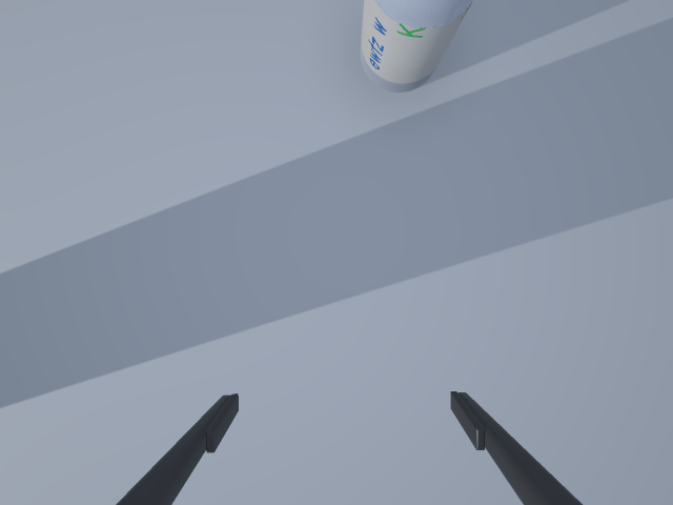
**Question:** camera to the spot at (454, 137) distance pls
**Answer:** About 245 mm.

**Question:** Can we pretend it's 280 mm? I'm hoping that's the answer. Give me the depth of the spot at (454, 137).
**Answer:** About 245 mm.

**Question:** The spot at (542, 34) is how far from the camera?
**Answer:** About 241 mm.

